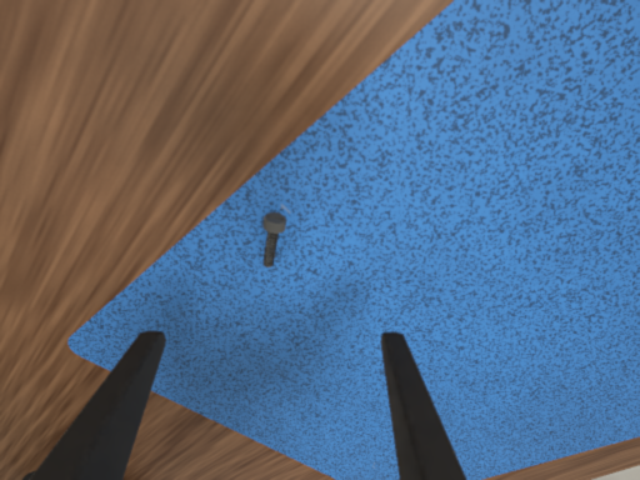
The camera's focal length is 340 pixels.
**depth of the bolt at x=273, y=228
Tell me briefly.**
Approximately 11 cm.

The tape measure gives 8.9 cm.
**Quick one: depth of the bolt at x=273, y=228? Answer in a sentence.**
The answer is 8.9 cm.

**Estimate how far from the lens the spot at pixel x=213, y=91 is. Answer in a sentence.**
The depth is 7.5 cm.

